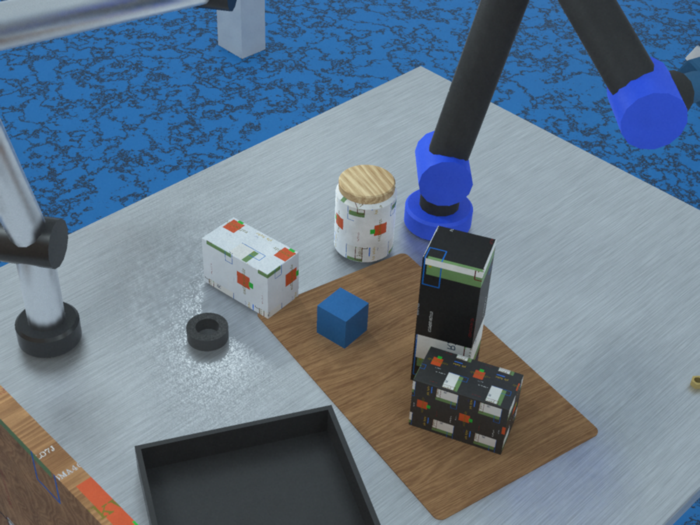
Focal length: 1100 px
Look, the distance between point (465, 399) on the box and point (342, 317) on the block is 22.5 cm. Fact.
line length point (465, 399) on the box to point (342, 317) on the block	22.5 cm
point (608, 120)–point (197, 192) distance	224.3 cm
